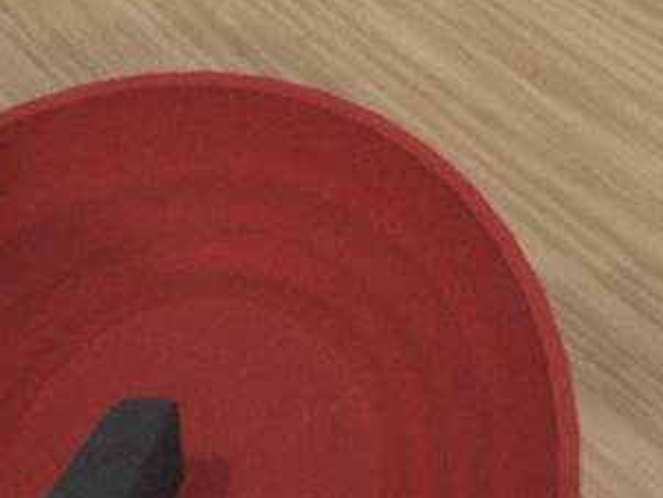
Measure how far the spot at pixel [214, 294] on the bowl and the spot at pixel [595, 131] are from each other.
8.9cm

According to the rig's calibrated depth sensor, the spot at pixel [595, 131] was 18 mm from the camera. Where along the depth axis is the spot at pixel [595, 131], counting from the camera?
18 mm can't be right. It looks like about 18.2cm.

